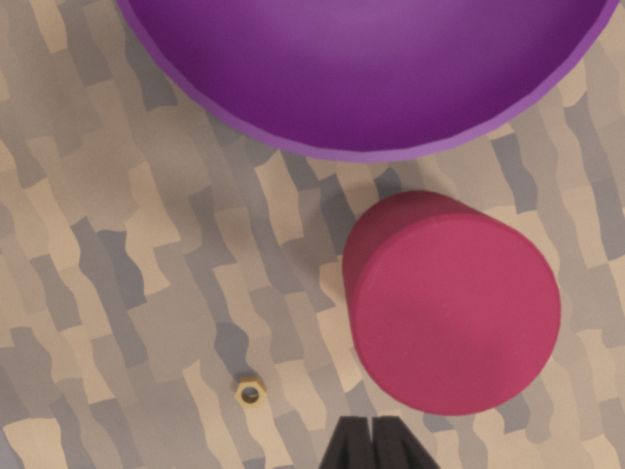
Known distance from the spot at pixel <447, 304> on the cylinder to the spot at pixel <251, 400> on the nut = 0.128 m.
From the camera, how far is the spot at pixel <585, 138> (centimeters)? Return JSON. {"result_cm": 25.7}
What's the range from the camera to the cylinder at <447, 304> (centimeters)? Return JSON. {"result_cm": 18.6}
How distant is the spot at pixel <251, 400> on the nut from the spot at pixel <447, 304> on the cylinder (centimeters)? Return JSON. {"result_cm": 12.8}
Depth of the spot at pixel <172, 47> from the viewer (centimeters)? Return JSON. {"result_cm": 21.7}
